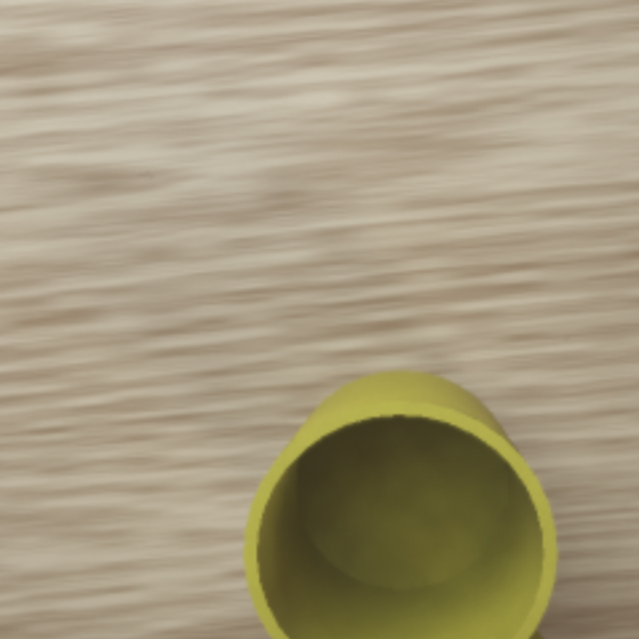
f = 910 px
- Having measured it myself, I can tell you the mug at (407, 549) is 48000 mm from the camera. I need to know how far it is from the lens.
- Roughly 270 mm. The 48000 mm figure must have the wrong number or unit.
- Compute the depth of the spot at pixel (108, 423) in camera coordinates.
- 282 mm
